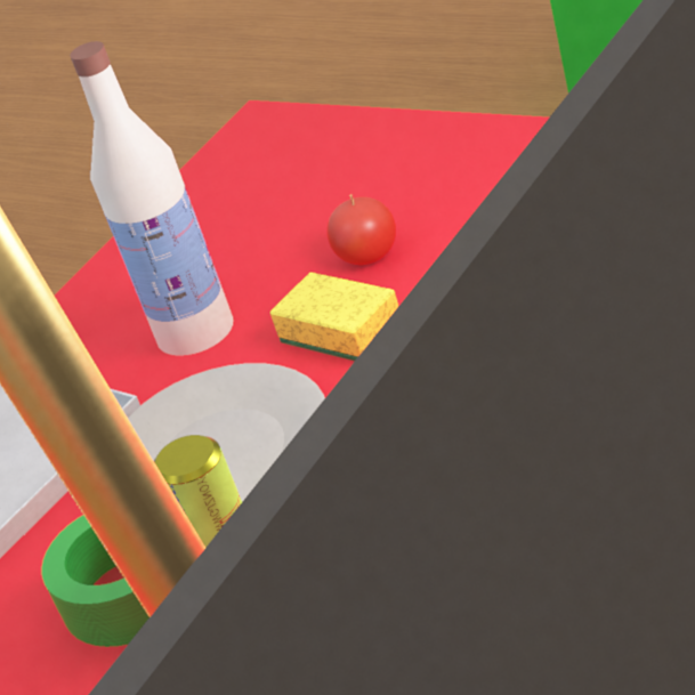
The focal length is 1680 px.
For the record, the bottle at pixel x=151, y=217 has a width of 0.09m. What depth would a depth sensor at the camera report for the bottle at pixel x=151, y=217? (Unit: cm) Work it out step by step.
Actual size ≈ 9.0 cm, as given
Edges: (104, 213), (181, 182)
Apparent size = sqrt((181 - 104)^2 + (213 - 182)^2) = 83 px
Distance from the camera = focal length * actual size / apparent size = 1680 * 9.0 / 83 = 182.2 cm
